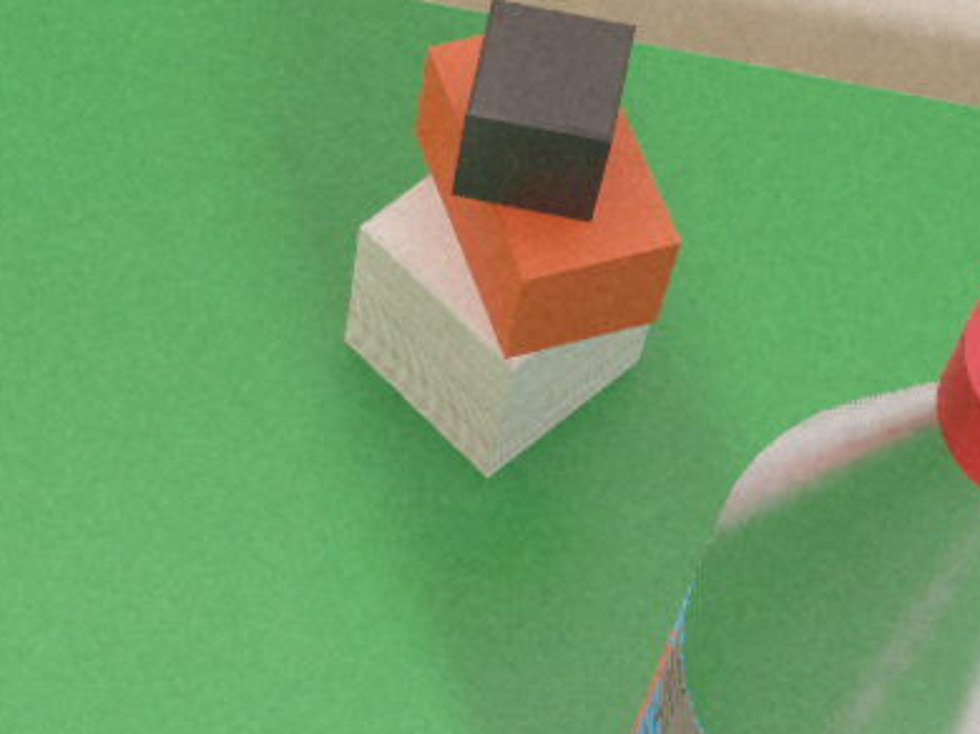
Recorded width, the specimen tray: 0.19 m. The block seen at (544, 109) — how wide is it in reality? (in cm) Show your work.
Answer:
Distance from the camera ~ 48.4 cm
Edges: (471, 95), (614, 124)
Size in pixels = sqrt((614 - 471)**2 + (124 - 95)**2) = 146 px
Focal length ~ 2770 px
Actual size = distance from the camera * size in pixels / focal length = 48.4 * 146 / 2770 = 2.6 cm
